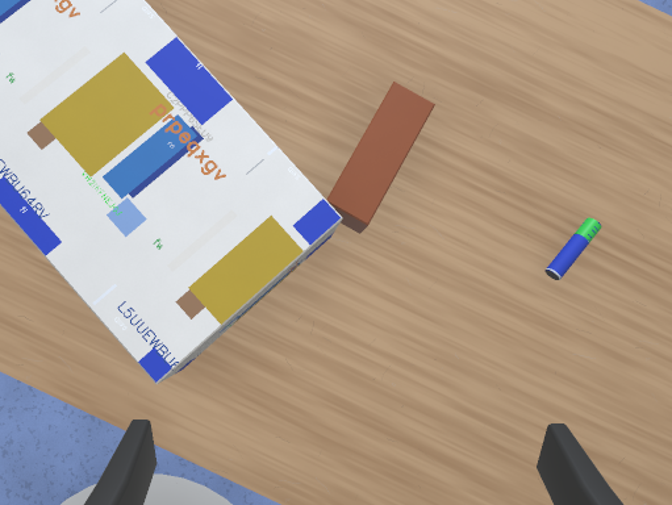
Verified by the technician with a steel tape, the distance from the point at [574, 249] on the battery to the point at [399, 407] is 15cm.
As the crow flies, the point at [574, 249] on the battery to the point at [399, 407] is 15cm.
